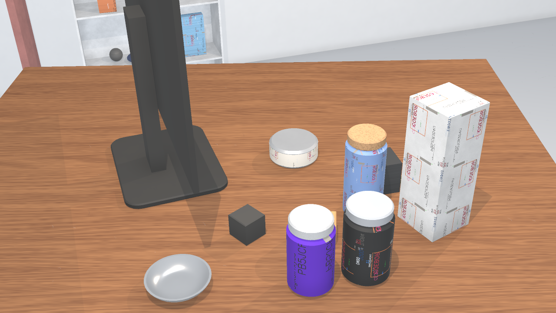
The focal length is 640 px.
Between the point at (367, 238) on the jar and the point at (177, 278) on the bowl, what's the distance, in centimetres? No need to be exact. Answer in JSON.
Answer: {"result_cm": 26}
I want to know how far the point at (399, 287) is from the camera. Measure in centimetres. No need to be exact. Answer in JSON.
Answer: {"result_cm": 85}
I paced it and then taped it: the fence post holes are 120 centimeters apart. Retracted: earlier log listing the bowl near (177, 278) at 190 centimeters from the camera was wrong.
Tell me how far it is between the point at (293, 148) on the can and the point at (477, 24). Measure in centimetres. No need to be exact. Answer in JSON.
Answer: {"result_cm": 292}
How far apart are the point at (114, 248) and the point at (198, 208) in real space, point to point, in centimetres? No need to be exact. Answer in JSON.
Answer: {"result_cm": 14}
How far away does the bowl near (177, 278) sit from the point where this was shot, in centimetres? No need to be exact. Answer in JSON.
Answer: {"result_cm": 87}
